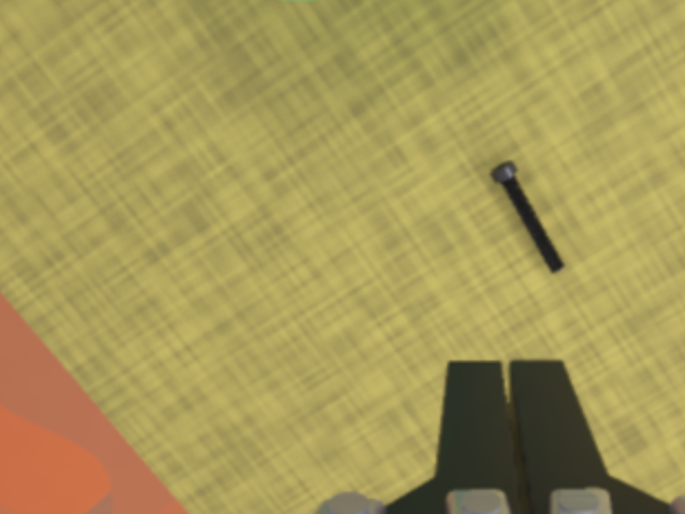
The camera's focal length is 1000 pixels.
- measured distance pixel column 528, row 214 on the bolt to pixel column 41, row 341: 183 millimeters
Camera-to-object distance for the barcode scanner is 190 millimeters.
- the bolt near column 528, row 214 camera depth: 338 millimeters
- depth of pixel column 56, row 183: 357 millimeters
